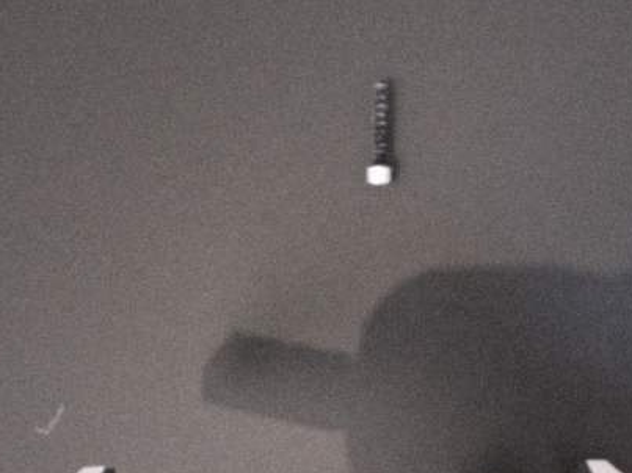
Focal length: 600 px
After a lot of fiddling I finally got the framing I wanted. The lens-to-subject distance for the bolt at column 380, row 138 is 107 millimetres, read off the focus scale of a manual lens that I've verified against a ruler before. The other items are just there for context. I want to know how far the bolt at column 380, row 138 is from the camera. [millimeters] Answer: You said it's 107 millimetres.
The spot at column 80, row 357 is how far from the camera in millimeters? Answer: That's 140 millimetres.
